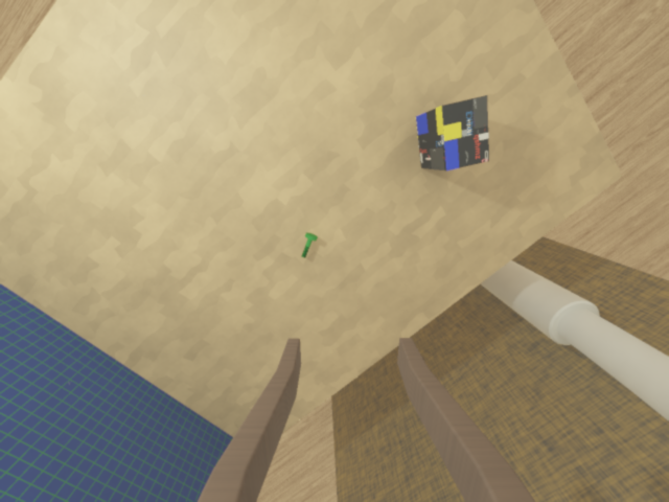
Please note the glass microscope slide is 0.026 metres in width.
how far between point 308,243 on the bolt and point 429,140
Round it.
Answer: 0.21 metres.
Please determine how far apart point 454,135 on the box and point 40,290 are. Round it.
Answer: 0.63 metres.
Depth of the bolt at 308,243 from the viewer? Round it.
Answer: 0.42 metres.
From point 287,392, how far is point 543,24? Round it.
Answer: 0.51 metres.
